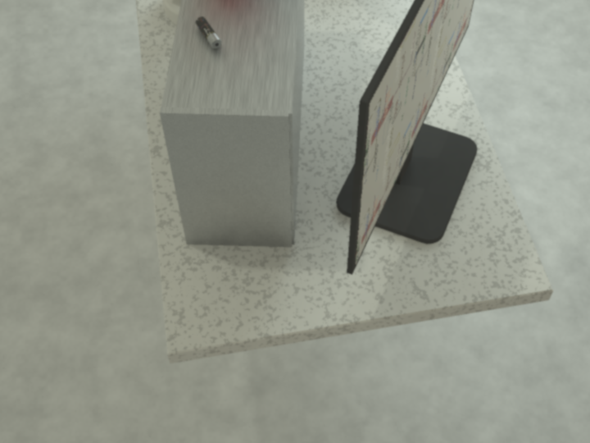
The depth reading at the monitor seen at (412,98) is 105.1 centimetres.
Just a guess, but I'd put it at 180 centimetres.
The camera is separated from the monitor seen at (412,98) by 105.1 centimetres.
